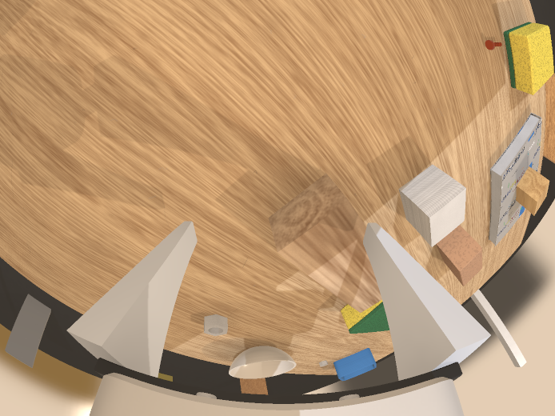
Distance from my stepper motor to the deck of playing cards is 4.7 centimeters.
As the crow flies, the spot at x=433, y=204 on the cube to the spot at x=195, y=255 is 18.6 centimeters.
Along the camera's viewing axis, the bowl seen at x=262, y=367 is 30.7 centimeters out.
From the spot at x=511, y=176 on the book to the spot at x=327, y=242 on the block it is 27 centimeters.
